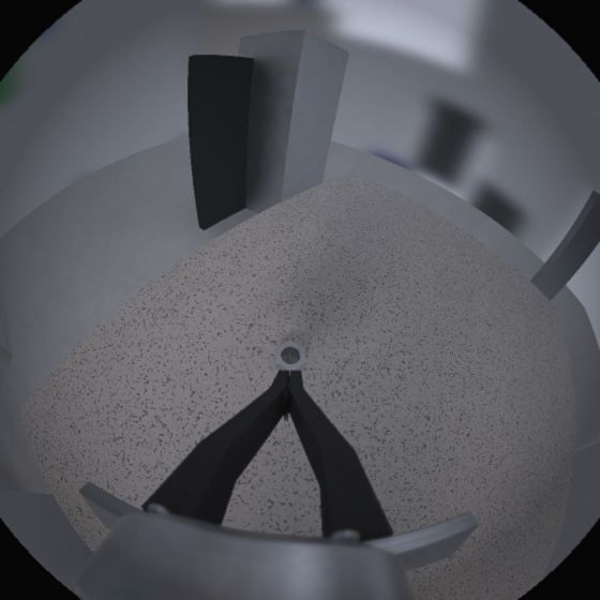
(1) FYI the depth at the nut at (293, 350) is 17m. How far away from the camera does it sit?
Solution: It looks closer to 0.206m, so I'd double-check that 17m.
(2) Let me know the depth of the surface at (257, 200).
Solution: 1.587m
